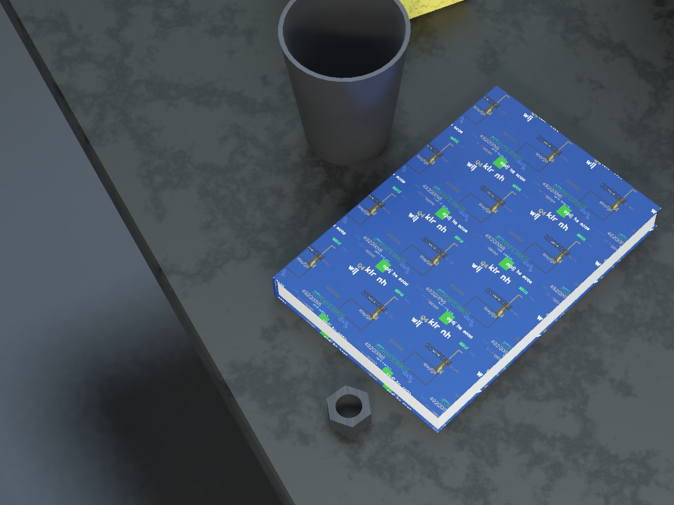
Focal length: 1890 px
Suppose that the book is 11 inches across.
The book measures 11 inches across.
